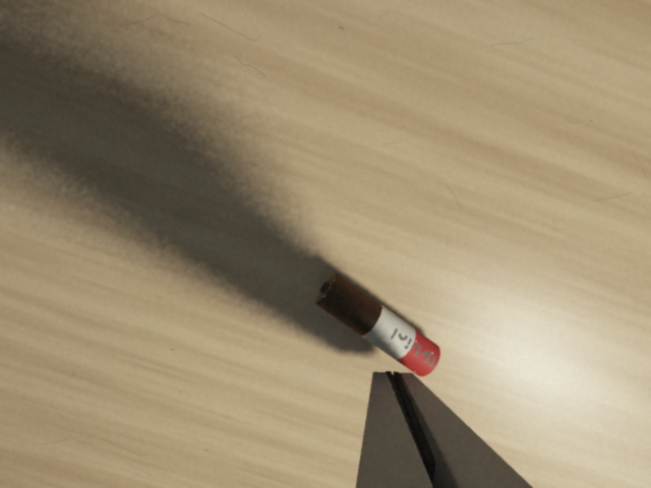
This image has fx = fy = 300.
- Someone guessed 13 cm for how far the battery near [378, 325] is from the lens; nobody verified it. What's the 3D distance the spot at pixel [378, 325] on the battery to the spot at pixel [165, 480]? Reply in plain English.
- Between the spot at pixel [378, 325] on the battery and the spot at pixel [165, 480], the distance is 13 cm.
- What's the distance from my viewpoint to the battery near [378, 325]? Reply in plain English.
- The z-distance from the camera to the battery near [378, 325] is 10.8 cm.
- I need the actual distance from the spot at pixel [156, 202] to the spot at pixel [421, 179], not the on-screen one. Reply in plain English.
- The straight-line distance between the spot at pixel [156, 202] and the spot at pixel [421, 179] is 10.2 cm.
